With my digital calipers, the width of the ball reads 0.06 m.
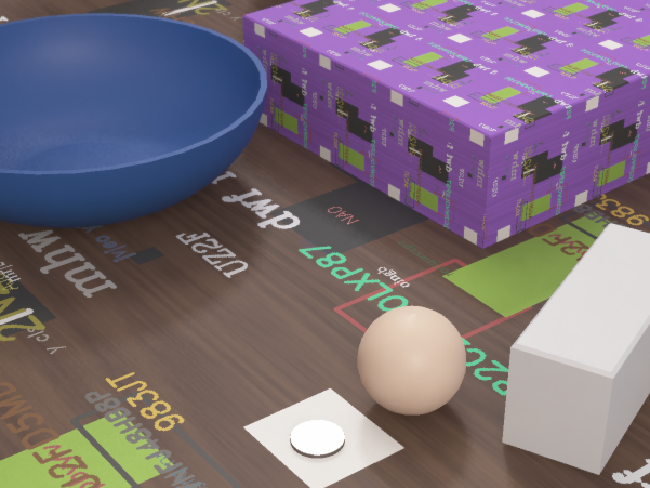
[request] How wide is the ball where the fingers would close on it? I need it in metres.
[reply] 0.06
